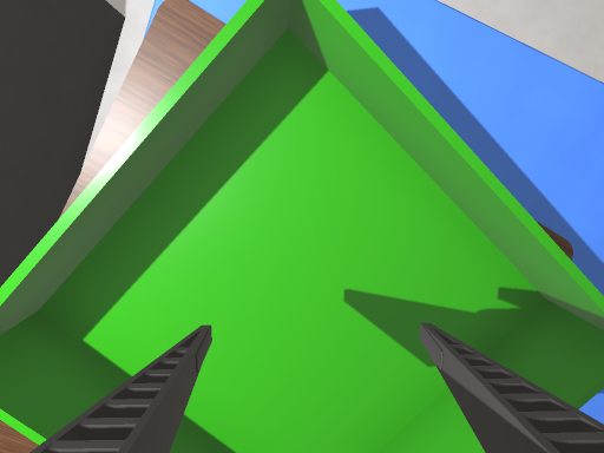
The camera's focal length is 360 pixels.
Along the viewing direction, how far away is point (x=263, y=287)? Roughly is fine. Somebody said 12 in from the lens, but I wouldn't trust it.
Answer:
11 in.
